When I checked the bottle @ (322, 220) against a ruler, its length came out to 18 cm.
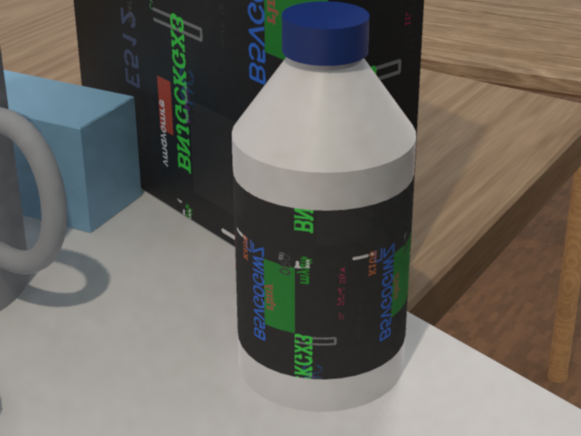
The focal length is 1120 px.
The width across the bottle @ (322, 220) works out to 8 cm.
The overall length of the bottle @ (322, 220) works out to 18 cm.
